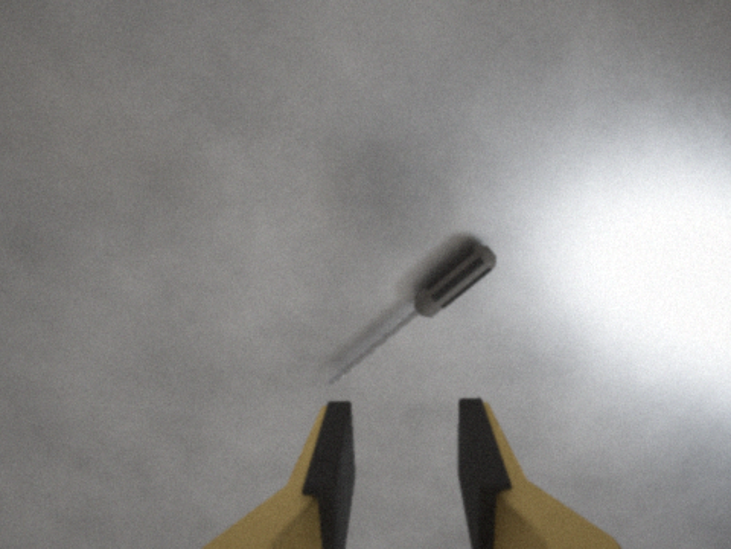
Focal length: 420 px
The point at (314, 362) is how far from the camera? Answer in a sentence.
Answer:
The depth at the point at (314, 362) is 8 inches.
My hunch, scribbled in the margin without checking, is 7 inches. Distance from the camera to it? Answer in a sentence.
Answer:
The camera is separated from the point at (314, 362) by 8 inches.
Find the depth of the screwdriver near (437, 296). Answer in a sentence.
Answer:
The range from the camera to the screwdriver near (437, 296) is 7 inches.
